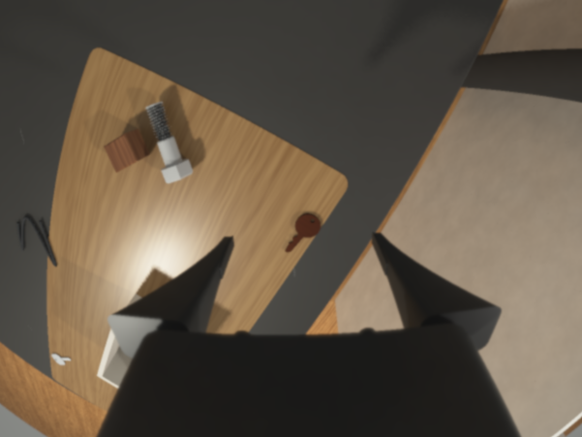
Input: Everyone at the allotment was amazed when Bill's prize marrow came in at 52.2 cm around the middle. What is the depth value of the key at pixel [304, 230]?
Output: 28.4 cm.
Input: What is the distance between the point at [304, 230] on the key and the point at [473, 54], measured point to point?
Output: 22.1 cm.
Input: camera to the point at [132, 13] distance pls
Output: 21.2 cm.
